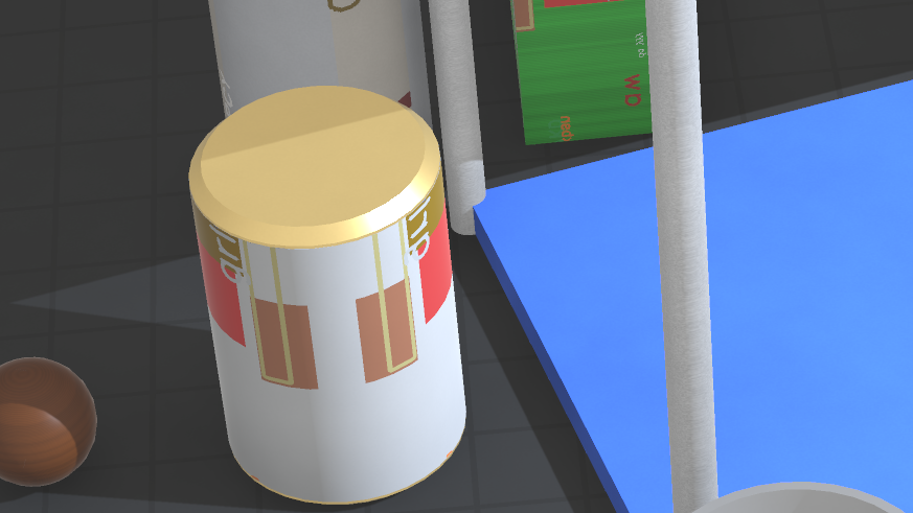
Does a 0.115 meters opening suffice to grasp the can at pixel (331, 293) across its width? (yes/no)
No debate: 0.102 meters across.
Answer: Yes
